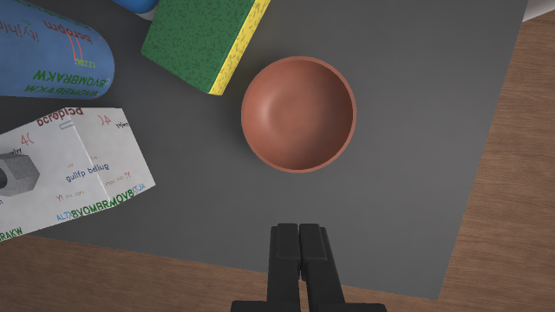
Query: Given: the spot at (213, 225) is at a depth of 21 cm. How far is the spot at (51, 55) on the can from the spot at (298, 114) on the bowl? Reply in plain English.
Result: Straight line: 16.7 cm.
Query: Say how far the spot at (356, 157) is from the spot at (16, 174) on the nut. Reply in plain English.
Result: 24.5 cm
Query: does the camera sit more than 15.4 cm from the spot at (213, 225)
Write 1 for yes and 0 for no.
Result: 1
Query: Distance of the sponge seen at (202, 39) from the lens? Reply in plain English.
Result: That's 14.6 cm.
